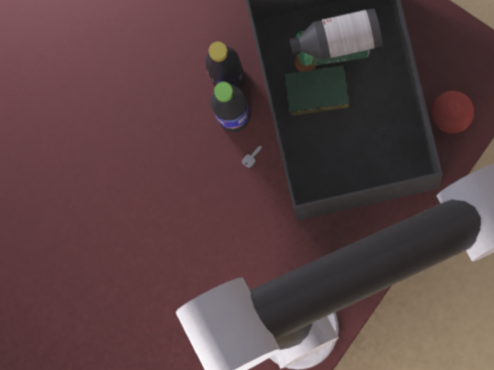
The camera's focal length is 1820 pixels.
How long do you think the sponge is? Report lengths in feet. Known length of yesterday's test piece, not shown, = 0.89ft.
0.3ft.
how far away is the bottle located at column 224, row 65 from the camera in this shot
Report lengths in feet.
10.2ft.
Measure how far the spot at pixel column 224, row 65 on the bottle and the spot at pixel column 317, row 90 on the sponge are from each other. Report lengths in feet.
0.7ft.
